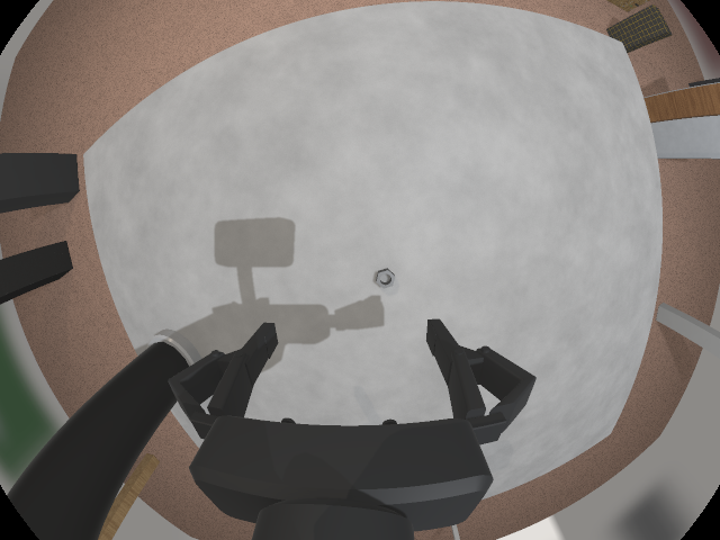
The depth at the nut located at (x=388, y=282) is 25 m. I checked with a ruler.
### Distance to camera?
25 m can't be right. It looks like about 24.6 cm.

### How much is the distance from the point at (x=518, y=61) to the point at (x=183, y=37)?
138.5 cm

